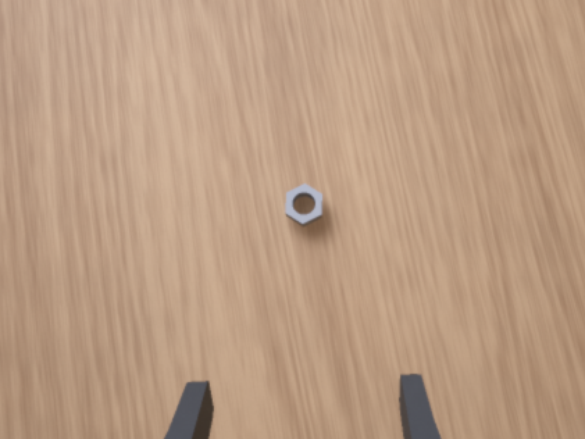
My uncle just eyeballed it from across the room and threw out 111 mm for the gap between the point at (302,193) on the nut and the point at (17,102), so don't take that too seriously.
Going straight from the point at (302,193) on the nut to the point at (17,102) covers 142 mm.
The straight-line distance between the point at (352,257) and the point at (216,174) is 74 mm.
